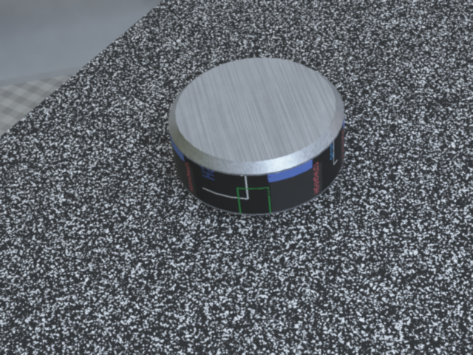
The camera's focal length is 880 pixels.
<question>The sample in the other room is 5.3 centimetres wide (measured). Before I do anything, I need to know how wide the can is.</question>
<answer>Around 8.2 centimetres</answer>
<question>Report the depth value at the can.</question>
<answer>Around 40.7 centimetres</answer>
